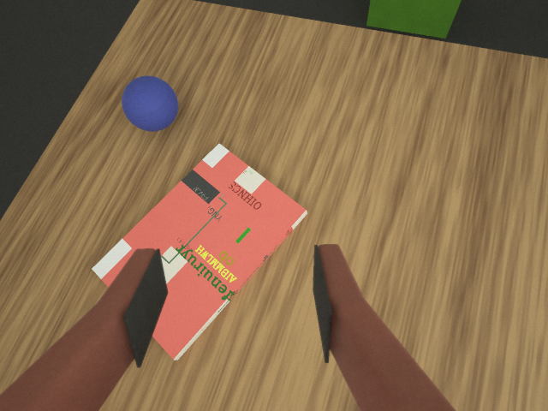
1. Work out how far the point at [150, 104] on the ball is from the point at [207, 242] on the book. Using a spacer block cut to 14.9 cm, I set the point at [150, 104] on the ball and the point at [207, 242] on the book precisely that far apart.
Using the given value, 14.9 cm.
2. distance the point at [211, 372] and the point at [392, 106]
I get 31.4 cm.
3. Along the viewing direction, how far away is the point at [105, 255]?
It's 34.4 cm away.
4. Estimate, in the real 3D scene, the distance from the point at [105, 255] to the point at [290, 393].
It comes to 21 cm.
